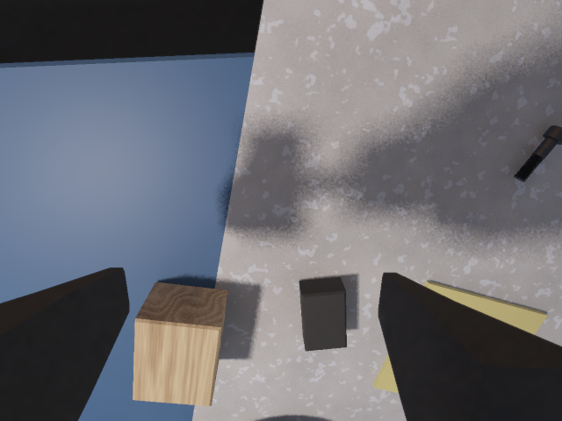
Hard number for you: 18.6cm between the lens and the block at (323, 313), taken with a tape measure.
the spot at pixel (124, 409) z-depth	22.4cm.
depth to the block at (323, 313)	18.6cm.
